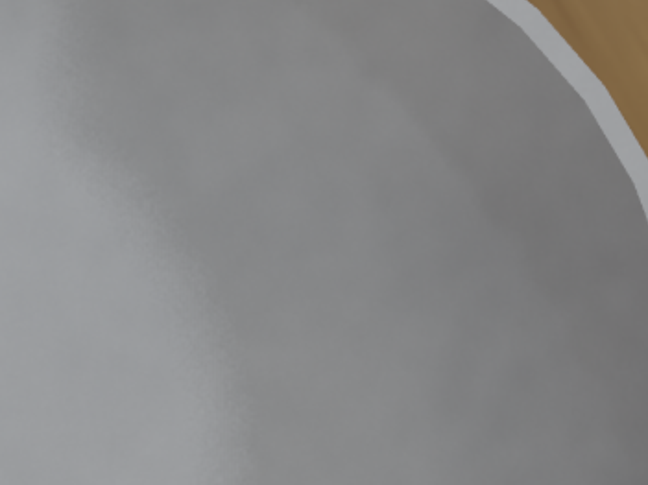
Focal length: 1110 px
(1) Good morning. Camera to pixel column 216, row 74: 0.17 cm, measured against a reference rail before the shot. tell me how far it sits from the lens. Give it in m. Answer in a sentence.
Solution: About 0.166 meters, going by the photo. Is 0.17 cm a typo?
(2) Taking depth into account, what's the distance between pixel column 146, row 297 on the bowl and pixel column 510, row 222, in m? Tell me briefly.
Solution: About 0.056 meters apart.
